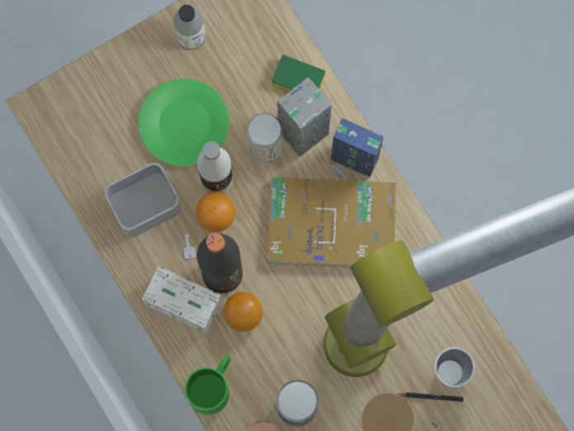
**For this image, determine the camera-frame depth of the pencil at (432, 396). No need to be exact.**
2.9 meters

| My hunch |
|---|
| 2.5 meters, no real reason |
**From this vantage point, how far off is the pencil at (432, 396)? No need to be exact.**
2.9 meters

